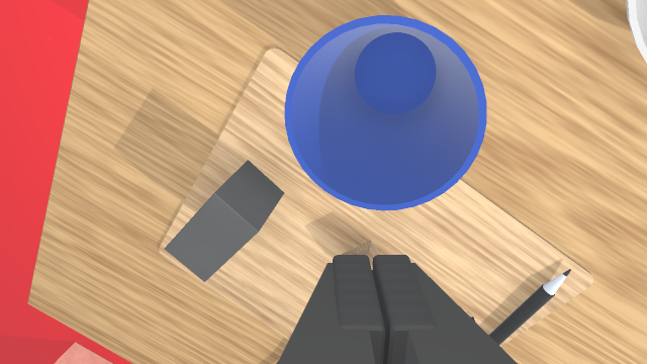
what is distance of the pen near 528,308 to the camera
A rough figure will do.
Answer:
0.31 m
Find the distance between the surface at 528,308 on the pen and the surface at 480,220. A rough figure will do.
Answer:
0.08 m
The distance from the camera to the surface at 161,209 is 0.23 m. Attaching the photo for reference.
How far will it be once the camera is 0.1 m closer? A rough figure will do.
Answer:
0.13 m
